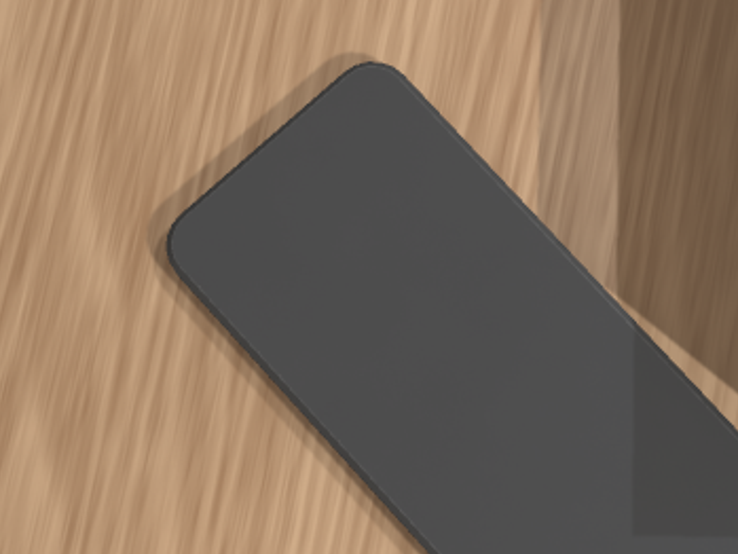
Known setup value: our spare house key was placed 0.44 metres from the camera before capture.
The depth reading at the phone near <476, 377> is 0.55 metres.
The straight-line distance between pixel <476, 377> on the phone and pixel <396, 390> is 0.02 metres.
